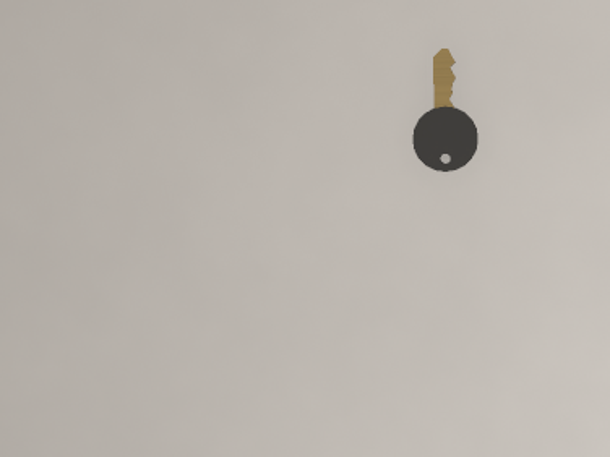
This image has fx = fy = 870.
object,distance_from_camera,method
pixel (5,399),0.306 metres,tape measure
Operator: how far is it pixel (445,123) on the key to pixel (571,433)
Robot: 0.103 metres.
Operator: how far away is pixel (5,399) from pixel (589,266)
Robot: 0.198 metres.
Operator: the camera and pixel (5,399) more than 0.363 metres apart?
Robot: No.
